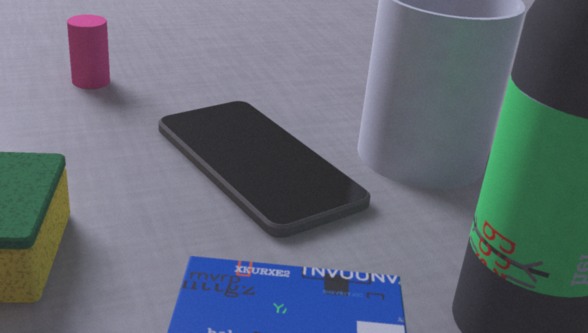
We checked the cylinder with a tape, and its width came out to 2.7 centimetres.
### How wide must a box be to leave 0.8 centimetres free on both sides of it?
4.3 centimetres.

